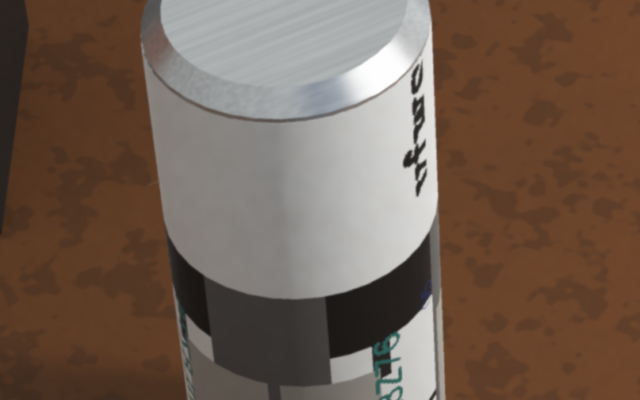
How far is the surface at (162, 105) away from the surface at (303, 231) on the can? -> 0.035 m
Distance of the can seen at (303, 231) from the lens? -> 0.533 m
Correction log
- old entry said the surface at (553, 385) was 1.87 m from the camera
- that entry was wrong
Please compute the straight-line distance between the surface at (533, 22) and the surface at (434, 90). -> 0.034 m
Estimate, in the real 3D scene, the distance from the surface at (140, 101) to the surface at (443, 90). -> 0.074 m
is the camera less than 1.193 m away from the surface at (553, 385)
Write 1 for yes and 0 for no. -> 1
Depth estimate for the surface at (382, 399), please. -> 0.571 m
